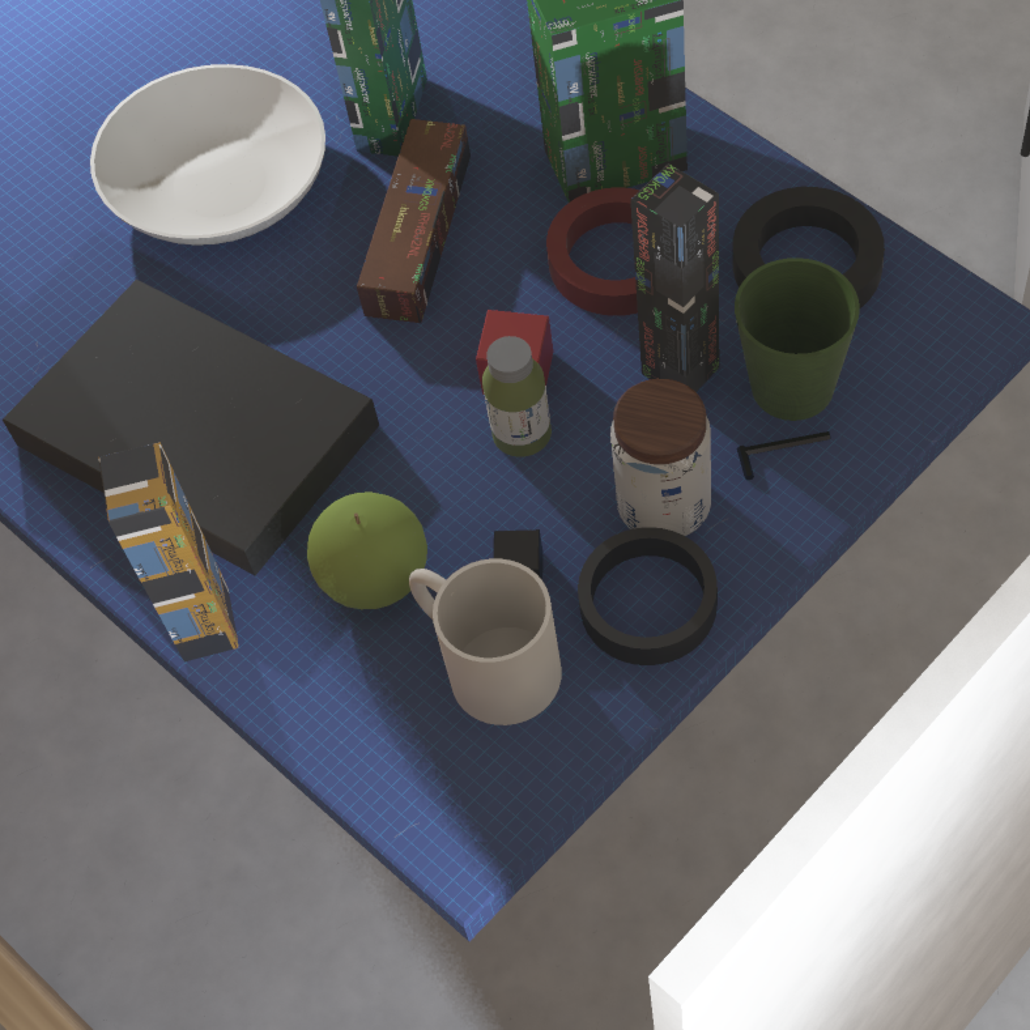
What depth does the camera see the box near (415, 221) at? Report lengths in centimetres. Estimated at 139.2 centimeters.
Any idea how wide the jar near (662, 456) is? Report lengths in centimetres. roughly 6.3 centimeters
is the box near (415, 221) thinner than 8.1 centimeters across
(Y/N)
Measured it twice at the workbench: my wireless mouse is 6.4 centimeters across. Y
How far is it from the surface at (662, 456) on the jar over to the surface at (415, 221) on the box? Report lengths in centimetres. I get 32.8 centimeters.
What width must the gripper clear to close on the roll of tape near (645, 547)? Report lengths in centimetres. I'd put it at 9.2 centimeters.
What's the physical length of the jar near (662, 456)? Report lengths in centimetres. 10.3 centimeters.
